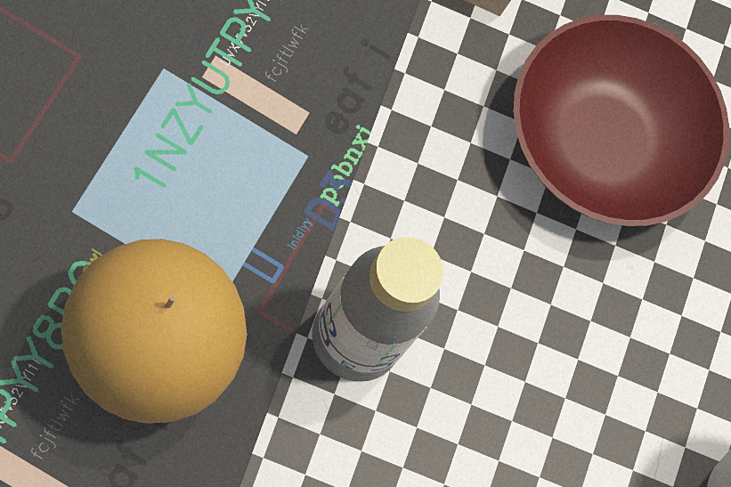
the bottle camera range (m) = 1.3
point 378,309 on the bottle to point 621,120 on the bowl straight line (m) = 0.2
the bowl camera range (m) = 1.4
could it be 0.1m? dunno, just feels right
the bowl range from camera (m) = 1.4
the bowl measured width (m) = 0.1
